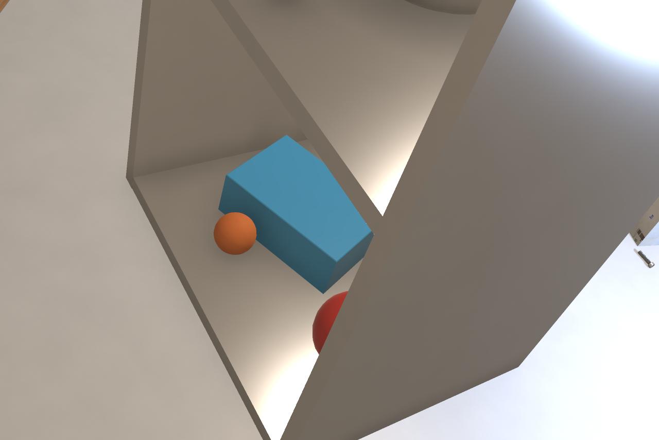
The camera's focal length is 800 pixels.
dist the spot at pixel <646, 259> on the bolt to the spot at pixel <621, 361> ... 6.7 inches
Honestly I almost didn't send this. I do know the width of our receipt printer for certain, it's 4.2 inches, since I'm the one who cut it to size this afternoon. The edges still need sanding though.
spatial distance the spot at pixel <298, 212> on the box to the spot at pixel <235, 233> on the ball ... 2.6 inches
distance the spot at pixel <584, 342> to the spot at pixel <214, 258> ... 16.3 inches
